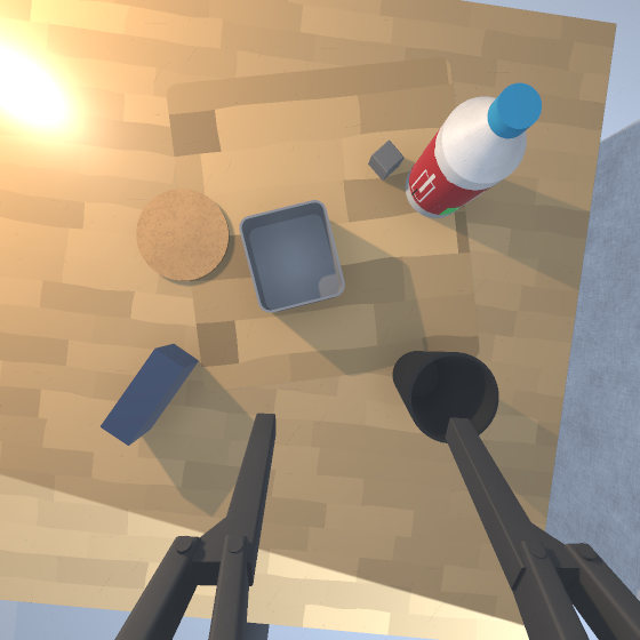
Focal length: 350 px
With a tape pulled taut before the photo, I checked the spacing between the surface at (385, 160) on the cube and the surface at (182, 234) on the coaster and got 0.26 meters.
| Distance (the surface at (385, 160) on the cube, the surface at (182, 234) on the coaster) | 0.26 meters. |
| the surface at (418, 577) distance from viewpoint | 0.453 meters. |
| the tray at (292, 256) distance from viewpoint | 0.431 meters. |
